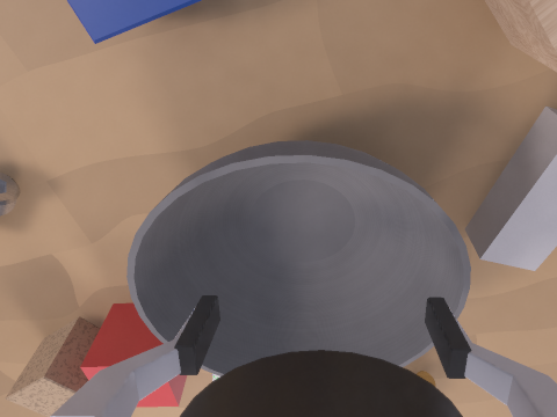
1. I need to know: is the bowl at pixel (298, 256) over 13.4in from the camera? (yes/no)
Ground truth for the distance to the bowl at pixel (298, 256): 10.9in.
No
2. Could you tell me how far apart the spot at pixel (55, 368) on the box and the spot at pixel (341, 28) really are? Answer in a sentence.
It comes to 12.1in.
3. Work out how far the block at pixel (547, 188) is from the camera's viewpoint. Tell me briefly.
Depth: 7.9in.
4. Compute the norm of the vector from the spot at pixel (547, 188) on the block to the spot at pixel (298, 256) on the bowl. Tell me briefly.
6.3in
